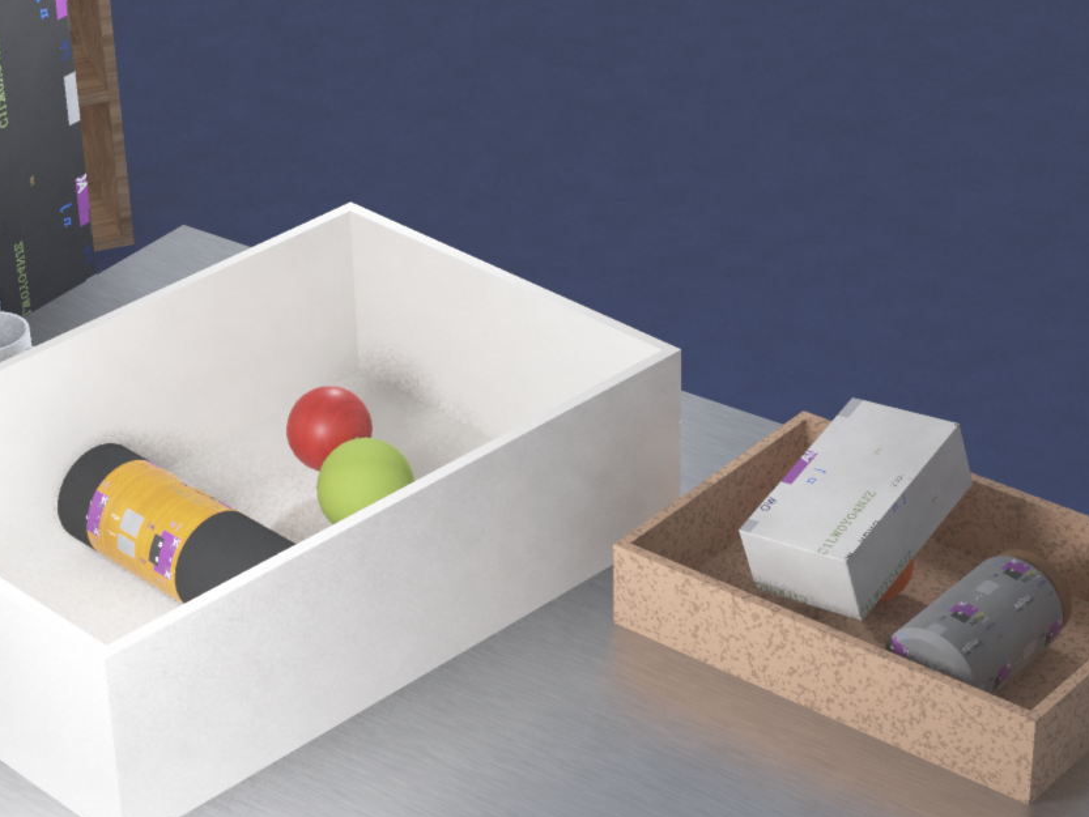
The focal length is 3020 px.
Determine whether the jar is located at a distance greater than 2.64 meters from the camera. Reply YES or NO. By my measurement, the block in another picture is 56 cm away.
NO

